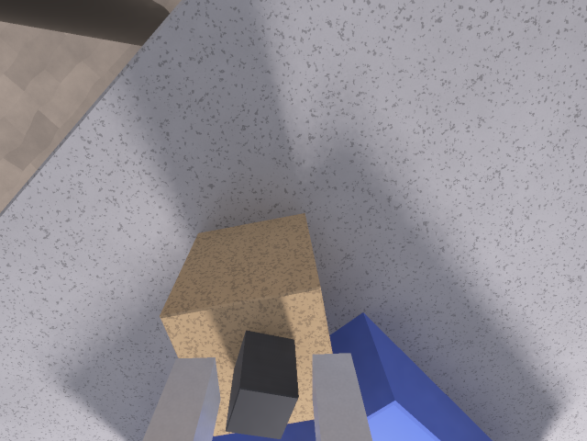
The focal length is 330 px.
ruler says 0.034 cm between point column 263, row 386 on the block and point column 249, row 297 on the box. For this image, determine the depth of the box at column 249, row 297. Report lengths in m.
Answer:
0.139 m from the camera.
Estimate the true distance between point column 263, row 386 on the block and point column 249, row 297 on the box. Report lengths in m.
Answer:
It looks closer to 0.034 m, so I'd double-check that 0.034 cm.
